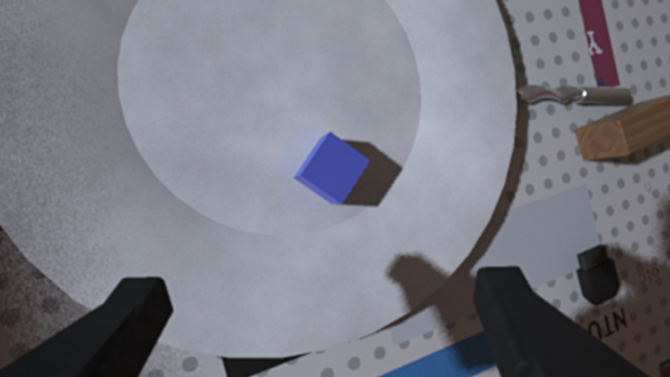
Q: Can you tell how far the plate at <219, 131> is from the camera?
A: 0.19 m
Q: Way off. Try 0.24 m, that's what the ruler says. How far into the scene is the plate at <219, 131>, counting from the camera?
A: 0.24 m
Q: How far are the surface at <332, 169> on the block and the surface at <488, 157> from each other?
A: 0.112 m
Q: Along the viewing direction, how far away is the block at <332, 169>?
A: 0.232 m
